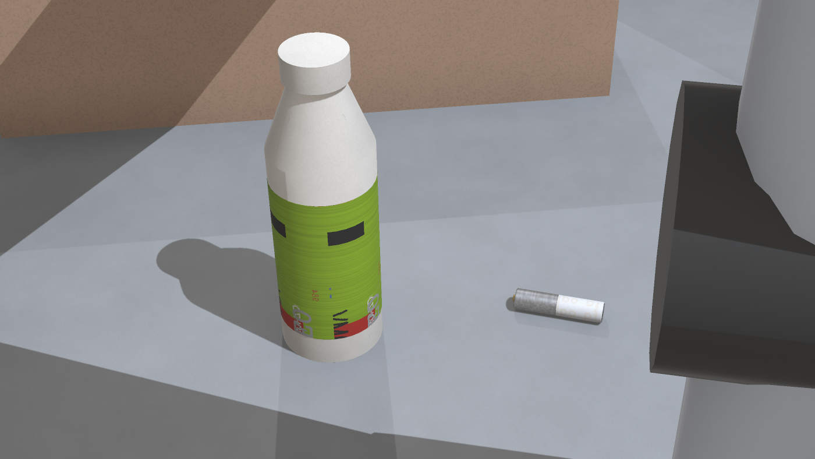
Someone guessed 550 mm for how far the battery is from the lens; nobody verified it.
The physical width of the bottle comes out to 48 mm.
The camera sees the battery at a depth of 597 mm.
